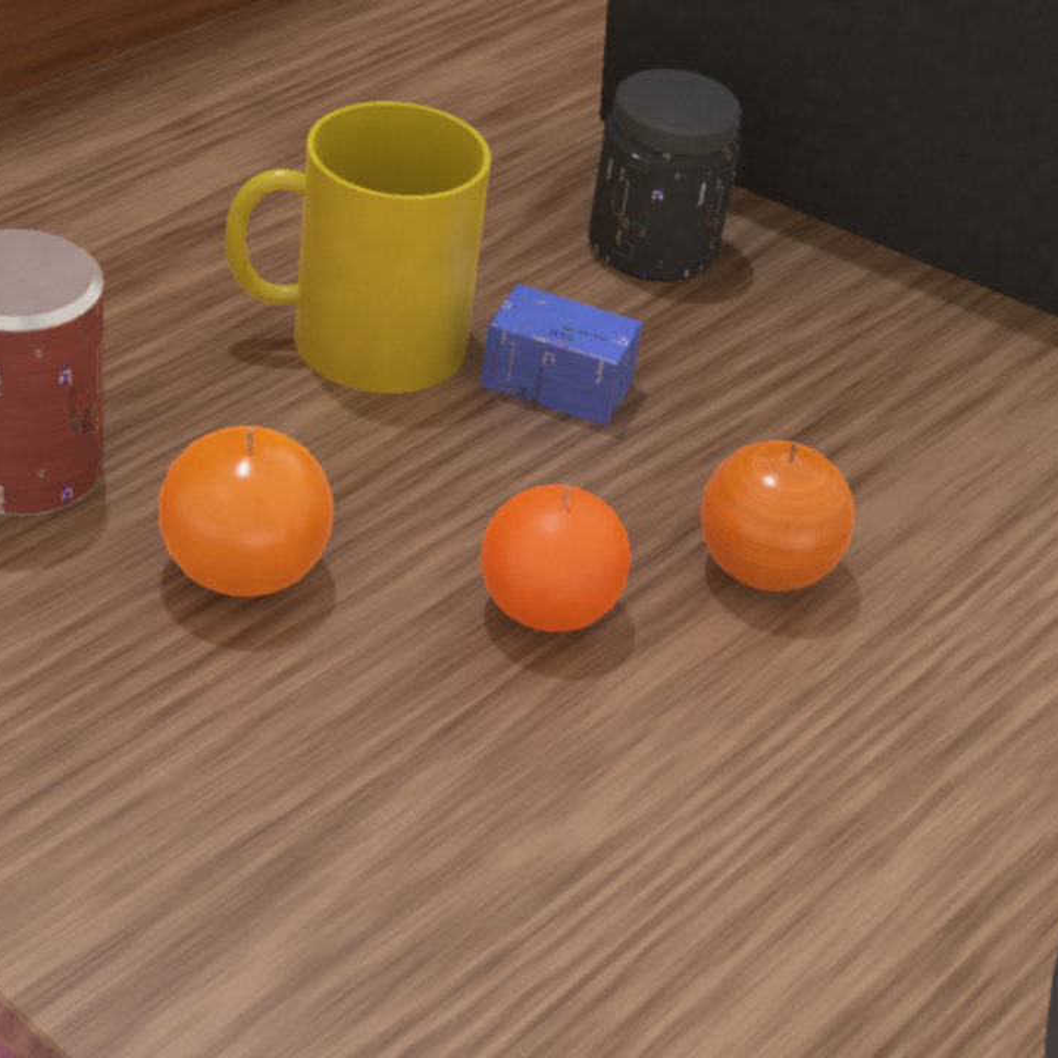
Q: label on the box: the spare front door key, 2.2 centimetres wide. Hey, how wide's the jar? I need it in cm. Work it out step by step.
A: Distance from the camera ≈ 120.6 cm
Edge pixels: (600, 164), (730, 186)
Span in the image = √((730 − 600)² + (186 − 164)²) = 132 px
Focal length ≈ 2290 px
True span = distance from the camera × span in the image / focal length = 120.6 × 132 / 2290 = 7.0 cm
